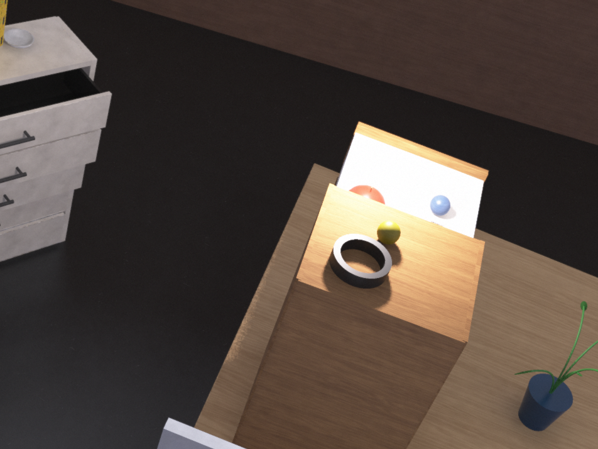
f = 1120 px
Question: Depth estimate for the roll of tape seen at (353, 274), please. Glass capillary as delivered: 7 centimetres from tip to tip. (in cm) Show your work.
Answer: Real size ≈ 9.7 cm
Edges: (333, 248), (387, 273)
Apparent size = sqrt((387 - 333)^2 + (273 - 248)^2) = 60 px
Distance = focal length * real size / apparent size = 1120 * 9.7 / 60 = 181.1 cm
